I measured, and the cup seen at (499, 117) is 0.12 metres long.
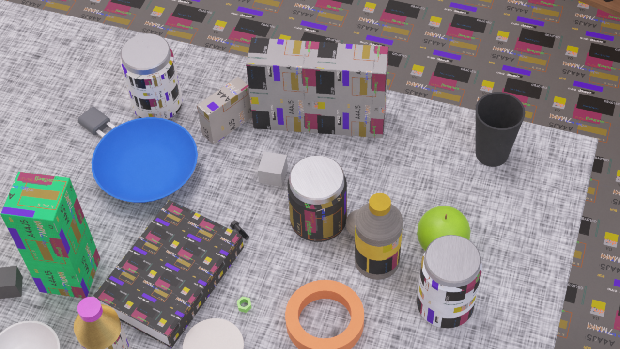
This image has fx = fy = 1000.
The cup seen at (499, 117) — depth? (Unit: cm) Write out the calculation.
Physical size = 12.0 cm (given)
Edges: (500, 92), (500, 165)
Apparent size = 165 - 92 = 73 px
Distance from the camera = focal length * physical size / apparent size = 1000 * 12.0 / 73 = 164.4 cm
